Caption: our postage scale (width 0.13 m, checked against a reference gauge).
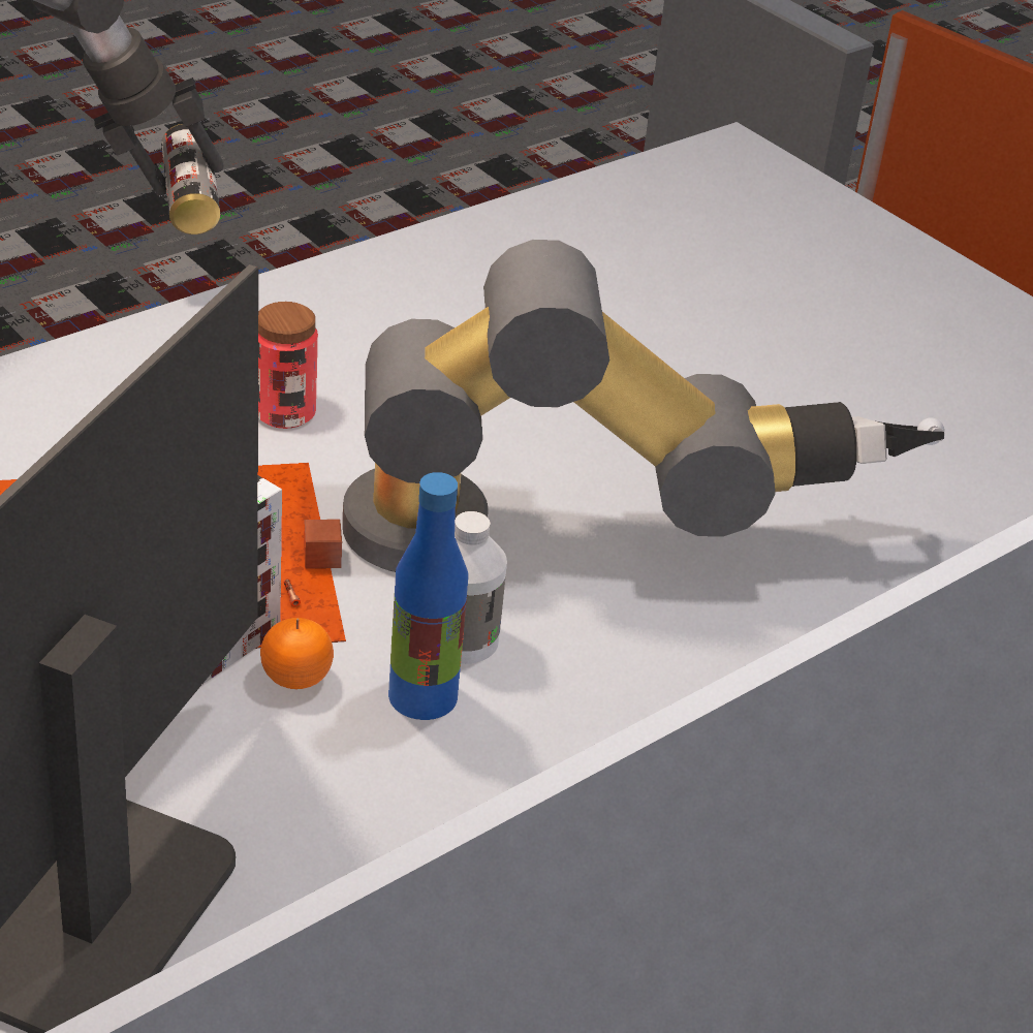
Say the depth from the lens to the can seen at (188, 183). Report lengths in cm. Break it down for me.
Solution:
Real size: about 5.2 cm
Edges: (165, 181), (214, 176)
Apparent size = sqrt((214 - 165)^2 + (181 - 176)^2) = 49 px
Focal length: about 1980 px
Distance from the camera = focal length * real size / apparent size = 1980 * 5.2 / 49 = 210.1 cm
